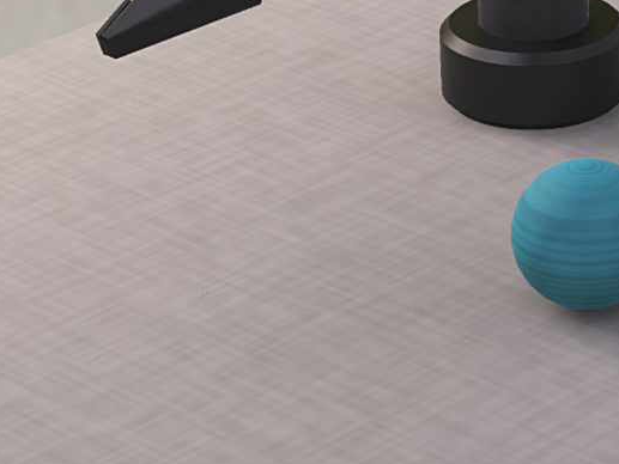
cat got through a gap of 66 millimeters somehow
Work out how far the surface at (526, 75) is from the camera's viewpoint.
1373 millimeters.
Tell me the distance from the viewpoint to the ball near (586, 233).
Close to 1204 millimeters.
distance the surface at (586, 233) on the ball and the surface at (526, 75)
Estimated: 182 millimeters.
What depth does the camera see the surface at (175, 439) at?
Estimated at 1166 millimeters.
